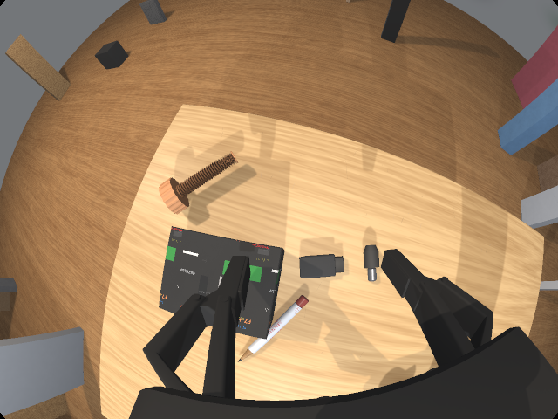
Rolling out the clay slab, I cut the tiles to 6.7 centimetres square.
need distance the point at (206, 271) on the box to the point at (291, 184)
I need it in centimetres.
12.7 centimetres

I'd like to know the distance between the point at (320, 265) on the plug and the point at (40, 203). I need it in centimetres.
228.8 centimetres

